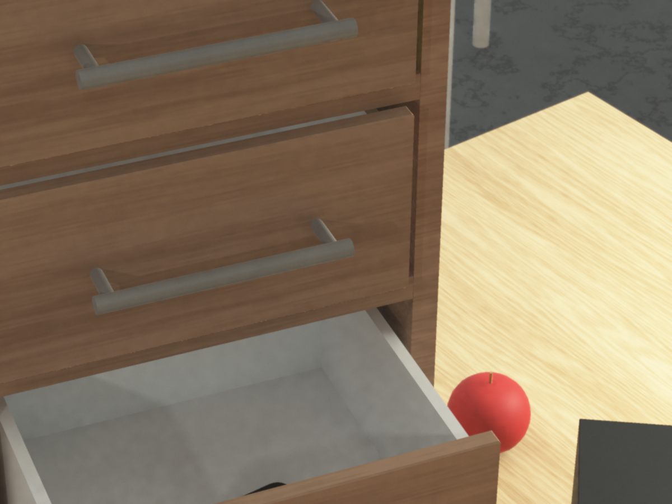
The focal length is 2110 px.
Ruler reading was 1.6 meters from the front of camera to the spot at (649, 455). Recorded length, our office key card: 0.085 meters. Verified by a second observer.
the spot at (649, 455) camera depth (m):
1.6
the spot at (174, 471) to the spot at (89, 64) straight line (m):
0.39
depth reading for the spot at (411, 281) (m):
1.398
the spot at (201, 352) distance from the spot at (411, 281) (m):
0.191
